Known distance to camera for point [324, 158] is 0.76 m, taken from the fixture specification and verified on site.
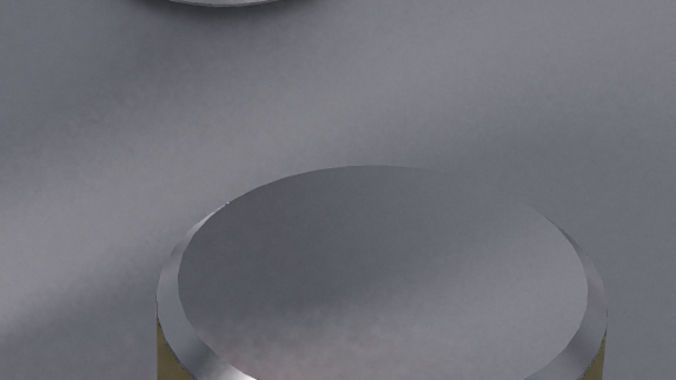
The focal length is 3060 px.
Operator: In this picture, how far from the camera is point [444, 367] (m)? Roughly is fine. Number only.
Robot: 0.63
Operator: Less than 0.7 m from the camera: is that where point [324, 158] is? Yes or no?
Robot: no
